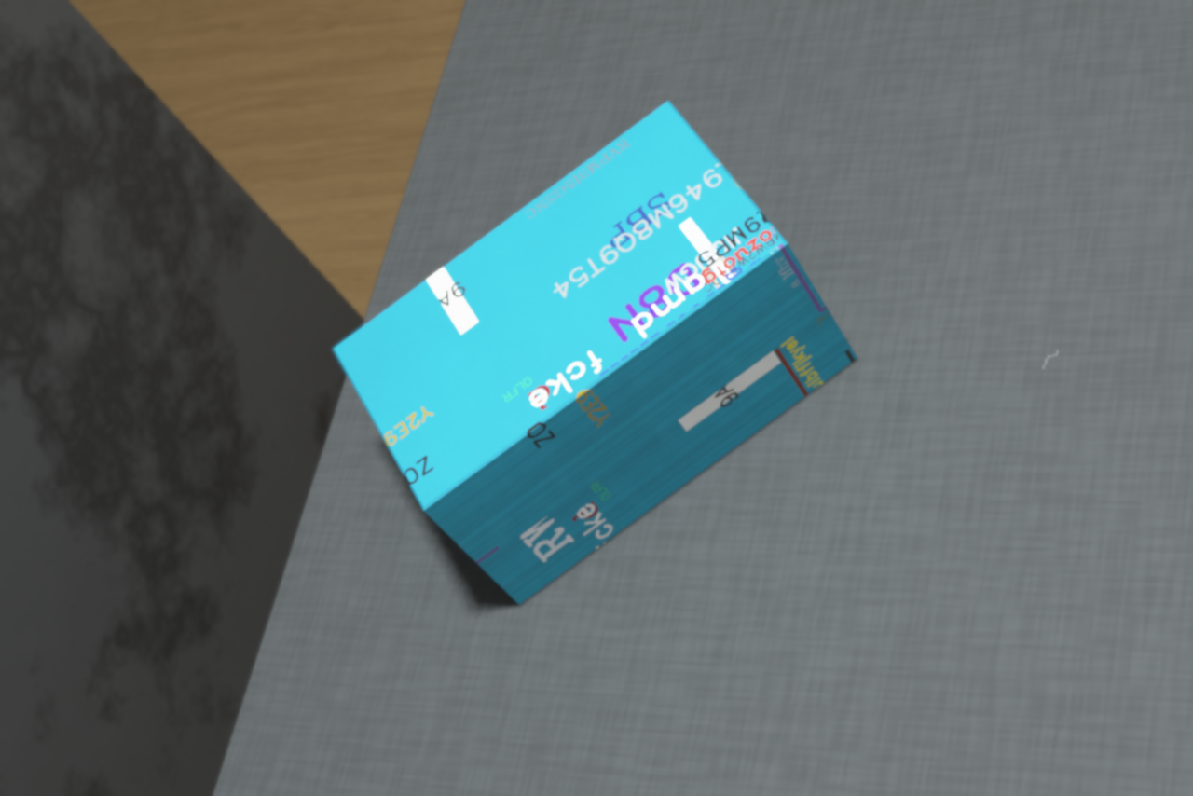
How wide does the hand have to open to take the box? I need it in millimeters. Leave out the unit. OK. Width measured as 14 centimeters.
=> 140
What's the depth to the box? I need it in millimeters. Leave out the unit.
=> 665
